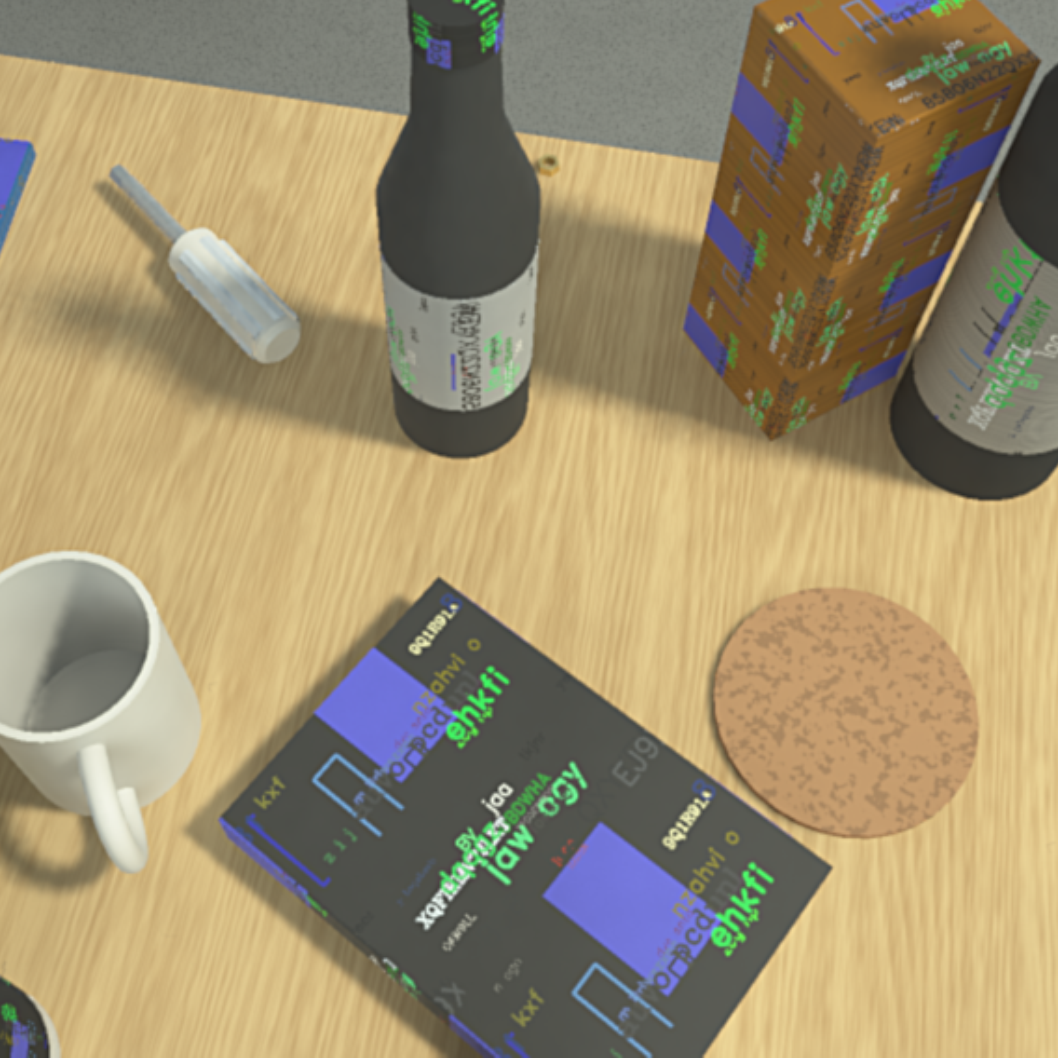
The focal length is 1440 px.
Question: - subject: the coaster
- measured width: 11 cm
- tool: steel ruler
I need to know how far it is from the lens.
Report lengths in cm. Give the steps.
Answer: Physical size ~ 11.0 cm (as stated)
Edges: (749, 617), (939, 807)
Size in pixels = sqrt((939 - 749)**2 + (807 - 617)**2) = 269 px
Distance from the camera = focal length * physical size / size in pixels = 1440 * 11.0 / 269 = 58.9 cm
